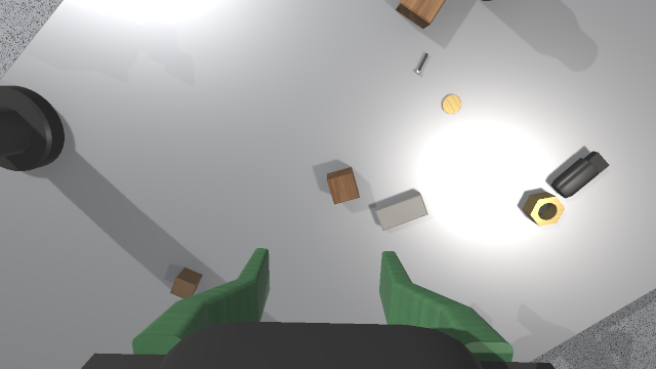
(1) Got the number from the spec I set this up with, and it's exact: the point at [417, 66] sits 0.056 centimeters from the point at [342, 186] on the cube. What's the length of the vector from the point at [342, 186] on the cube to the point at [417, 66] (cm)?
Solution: It looks closer to 14.4 centimeters, so I'd double-check that 0.056 centimeters.
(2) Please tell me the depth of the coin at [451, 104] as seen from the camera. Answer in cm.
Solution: 34.3 centimeters.
